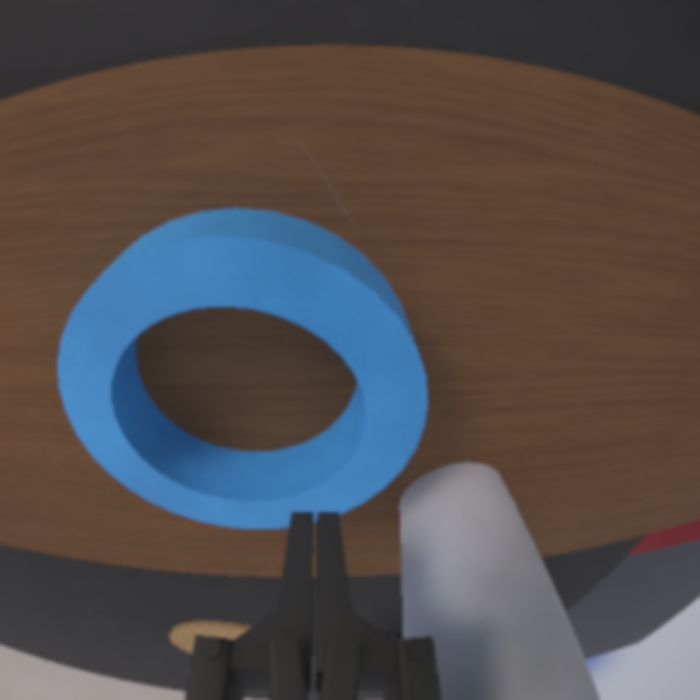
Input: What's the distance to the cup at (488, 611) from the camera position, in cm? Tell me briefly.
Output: Looks like 11.6 cm.
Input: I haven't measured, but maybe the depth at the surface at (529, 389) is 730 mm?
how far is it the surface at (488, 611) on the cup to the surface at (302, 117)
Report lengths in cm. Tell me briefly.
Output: It comes to 15 cm.
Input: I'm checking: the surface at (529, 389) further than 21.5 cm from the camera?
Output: No
